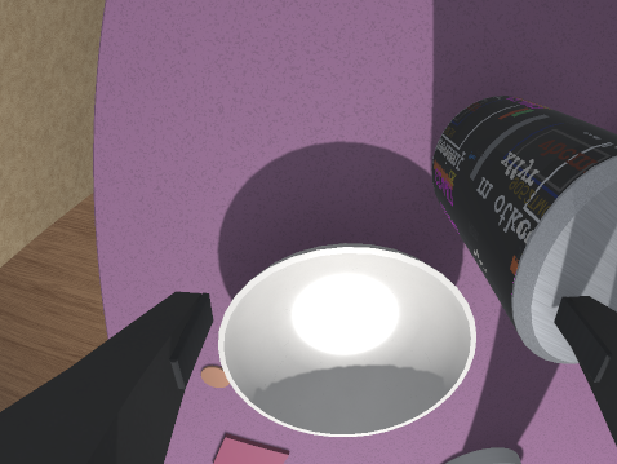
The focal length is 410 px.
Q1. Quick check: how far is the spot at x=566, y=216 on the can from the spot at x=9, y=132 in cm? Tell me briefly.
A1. I'd say 69.4 centimeters.

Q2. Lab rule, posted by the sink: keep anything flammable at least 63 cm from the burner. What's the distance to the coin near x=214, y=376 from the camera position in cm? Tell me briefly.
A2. Roughly 26.1 centimeters.

